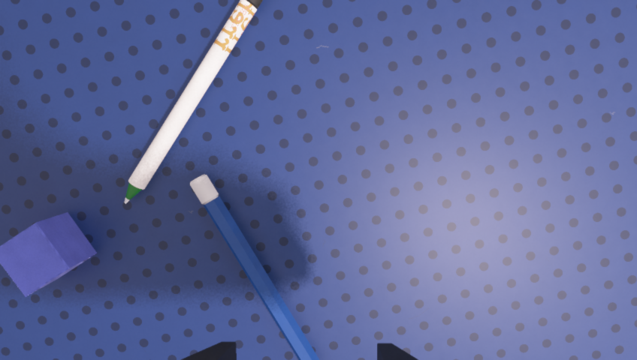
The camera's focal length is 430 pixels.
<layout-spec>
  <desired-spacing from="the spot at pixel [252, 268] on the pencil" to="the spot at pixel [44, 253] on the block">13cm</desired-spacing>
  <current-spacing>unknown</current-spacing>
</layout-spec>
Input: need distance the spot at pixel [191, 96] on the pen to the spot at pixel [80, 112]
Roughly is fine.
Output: 6cm or so.
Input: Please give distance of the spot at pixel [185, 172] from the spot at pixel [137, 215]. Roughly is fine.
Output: Around 4cm, point to point.
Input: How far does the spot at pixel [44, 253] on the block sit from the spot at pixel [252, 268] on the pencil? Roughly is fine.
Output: Straight line: 10cm.
